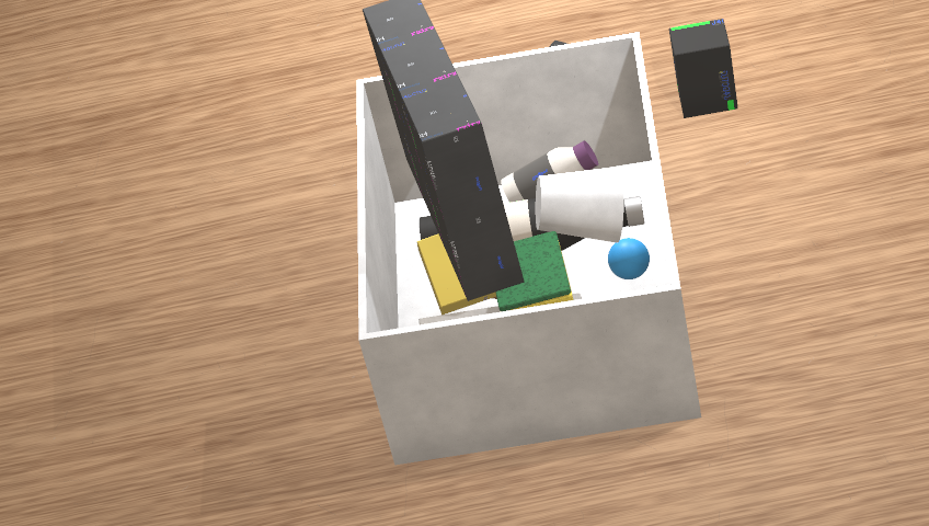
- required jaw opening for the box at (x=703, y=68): 0.06 m
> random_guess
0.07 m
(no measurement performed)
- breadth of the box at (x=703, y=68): 0.06 m
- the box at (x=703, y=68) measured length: 0.1 m
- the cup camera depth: 2.29 m
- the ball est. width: 0.04 m
